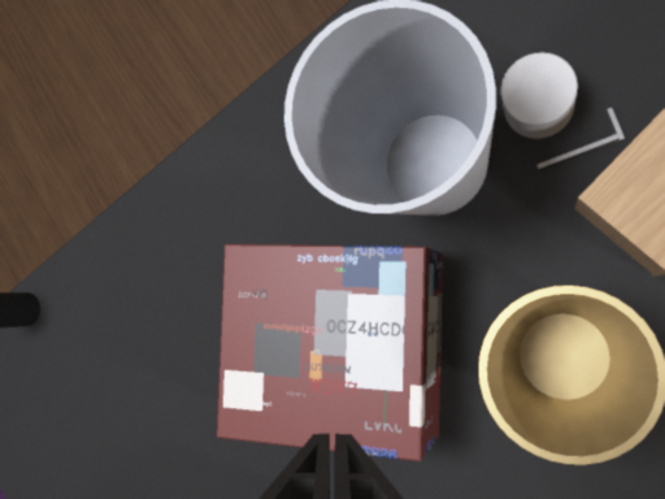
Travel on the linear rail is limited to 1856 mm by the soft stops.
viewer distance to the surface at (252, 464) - 374 mm
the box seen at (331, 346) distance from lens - 307 mm
